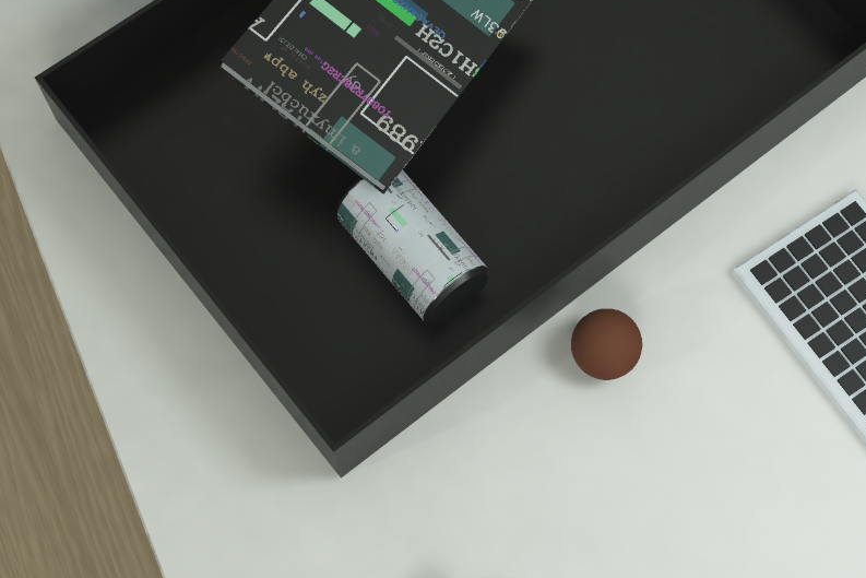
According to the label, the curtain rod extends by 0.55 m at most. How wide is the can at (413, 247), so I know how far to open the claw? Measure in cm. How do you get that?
Depth ≈ 126.2 cm
Opposite edges: (381, 269), (441, 216)
Apparent size = √((441 − 381)² + (269 − 216)²) = 80 px
Focal length ≈ 1590 px
Physical size = depth × apparent size ÷ focal length = 126.2 × 80 ÷ 1590 = 6.3 cm
